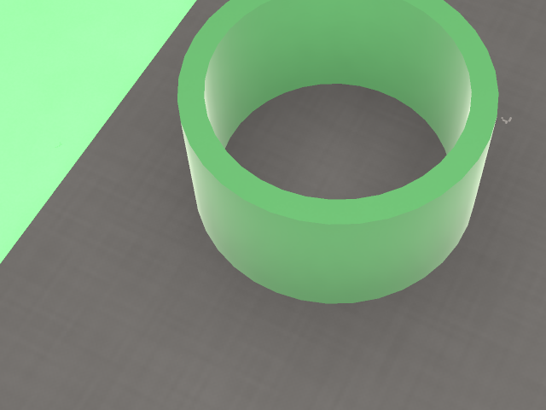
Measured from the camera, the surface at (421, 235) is 0.281 metres away.
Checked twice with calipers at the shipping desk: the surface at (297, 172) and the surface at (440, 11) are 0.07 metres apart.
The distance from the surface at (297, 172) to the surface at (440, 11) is 0.07 metres.
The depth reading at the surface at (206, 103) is 0.293 metres.
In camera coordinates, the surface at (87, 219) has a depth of 0.324 metres.
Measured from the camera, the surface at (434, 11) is 0.301 metres away.
